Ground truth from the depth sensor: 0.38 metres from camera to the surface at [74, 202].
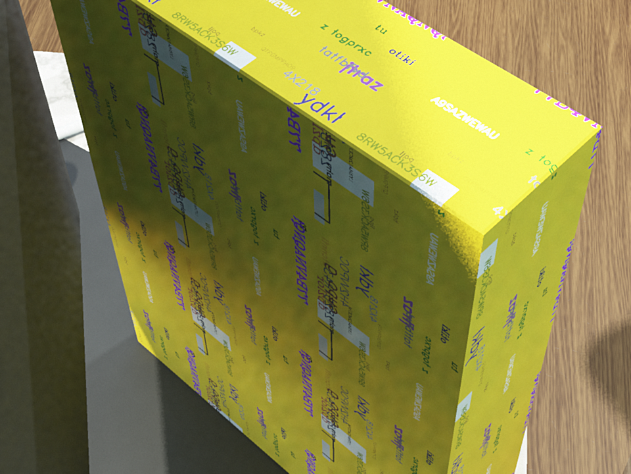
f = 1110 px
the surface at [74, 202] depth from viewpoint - 0.38 metres.
